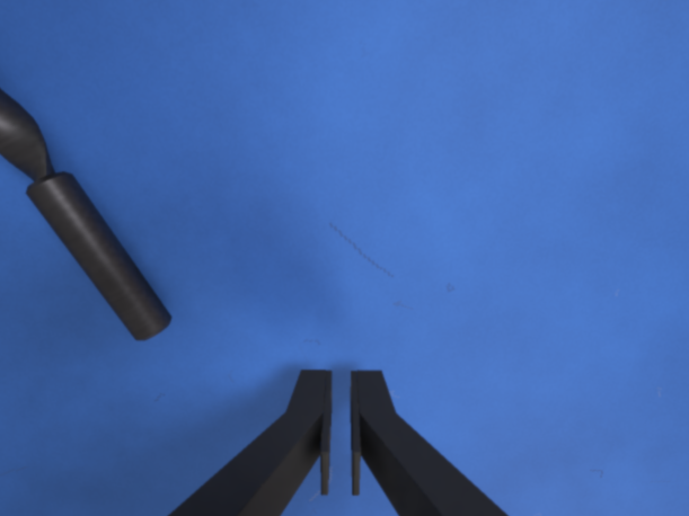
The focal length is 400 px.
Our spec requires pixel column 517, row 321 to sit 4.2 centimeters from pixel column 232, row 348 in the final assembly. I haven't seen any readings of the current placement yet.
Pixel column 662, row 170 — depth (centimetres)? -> 11.6 centimeters
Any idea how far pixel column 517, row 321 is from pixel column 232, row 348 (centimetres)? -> 9.2 centimeters
